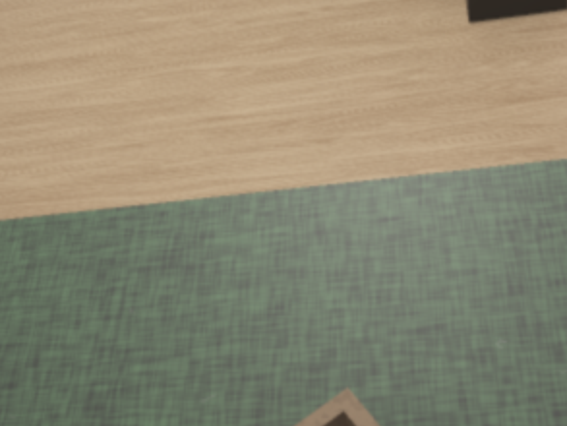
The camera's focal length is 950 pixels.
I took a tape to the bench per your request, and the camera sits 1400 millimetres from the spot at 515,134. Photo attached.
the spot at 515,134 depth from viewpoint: 1400 millimetres
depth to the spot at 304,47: 1618 millimetres
